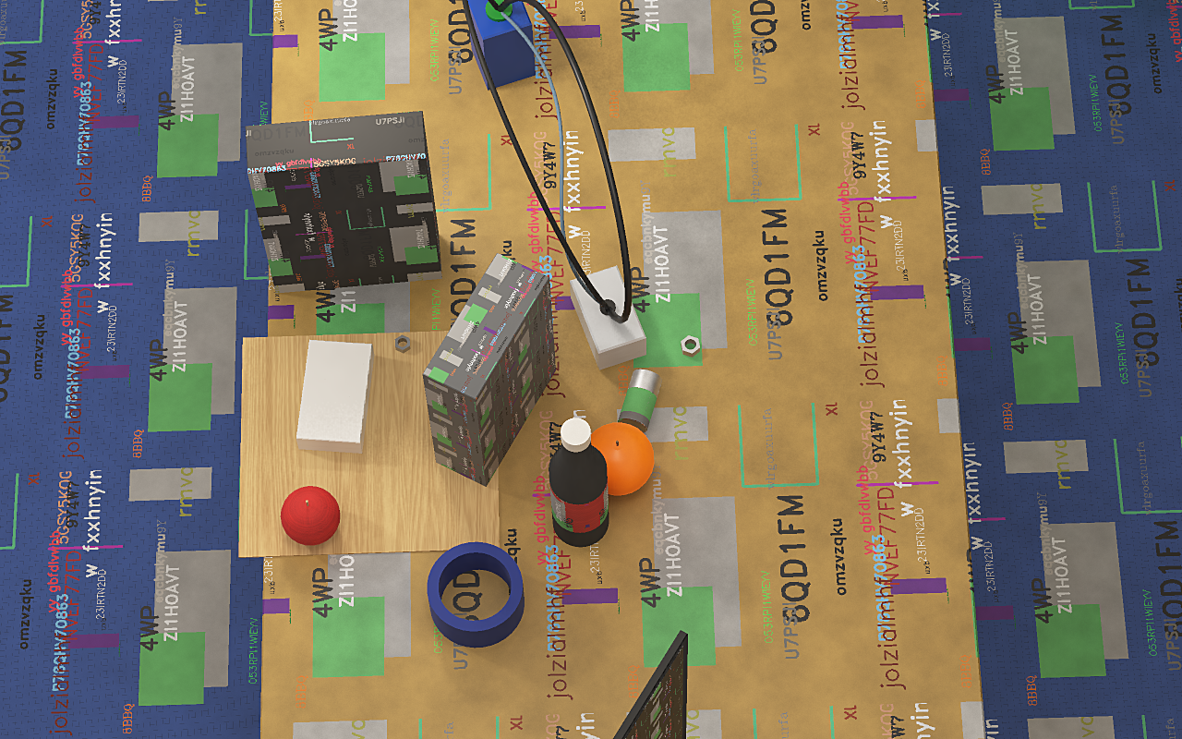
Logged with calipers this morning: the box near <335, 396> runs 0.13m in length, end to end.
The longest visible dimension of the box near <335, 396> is 0.13m.
